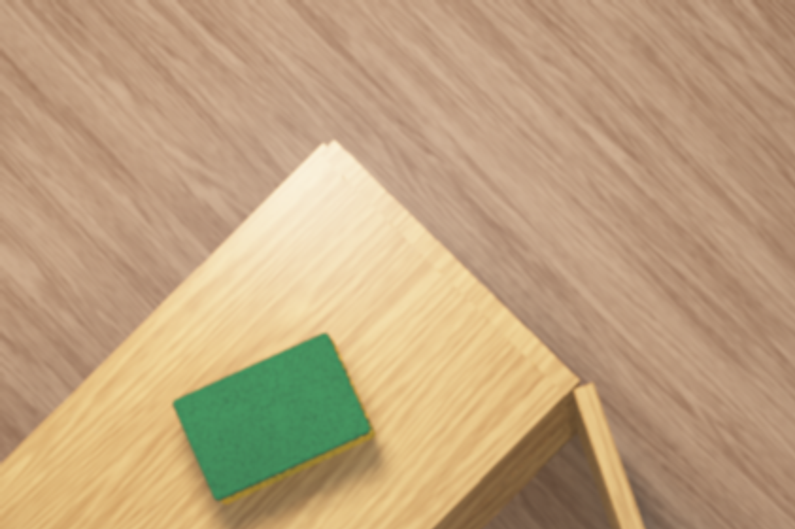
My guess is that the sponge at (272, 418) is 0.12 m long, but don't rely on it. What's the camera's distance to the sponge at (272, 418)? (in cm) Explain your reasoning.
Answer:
Real size ≈ 10.9 cm
Edges: (195, 454), (352, 383)
Size in the image = √((352 - 195)² + (454 - 383)²) = 172 px
Focal length ≈ 2660 px
Depth = focal length × real size / size in the image = 2660 × 10.9 / 172 = 168.6 cm
